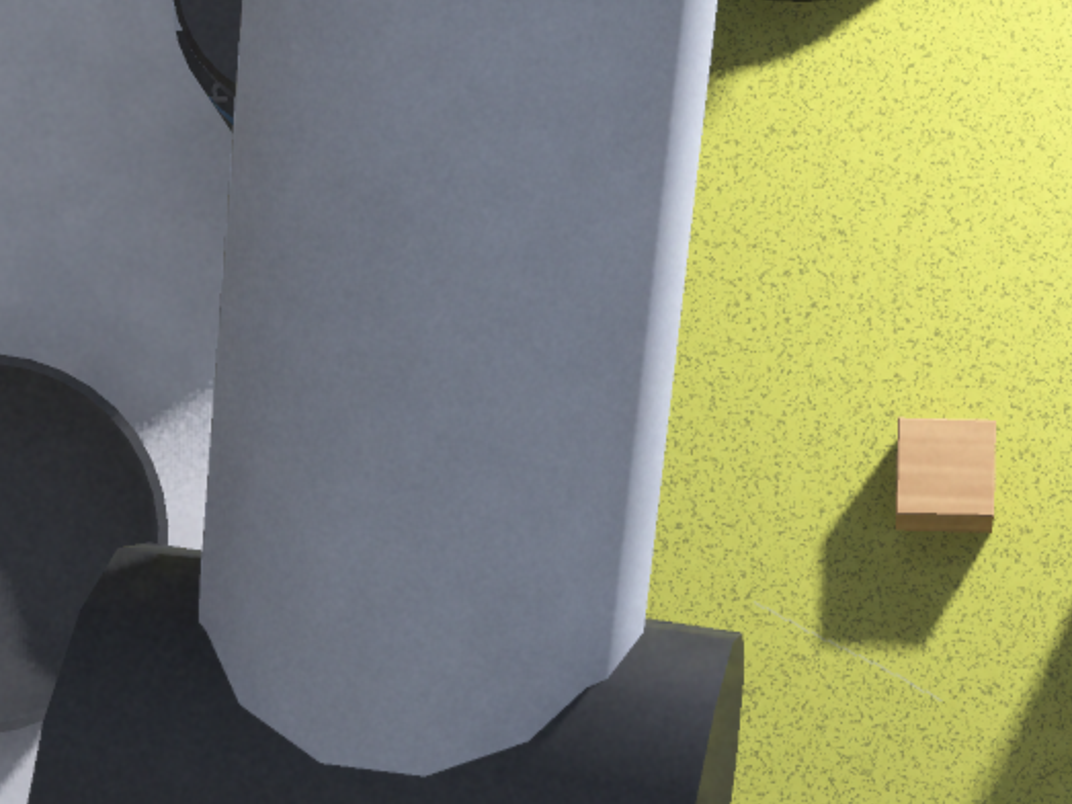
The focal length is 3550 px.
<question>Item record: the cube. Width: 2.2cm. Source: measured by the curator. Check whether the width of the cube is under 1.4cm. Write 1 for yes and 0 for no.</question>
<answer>0</answer>
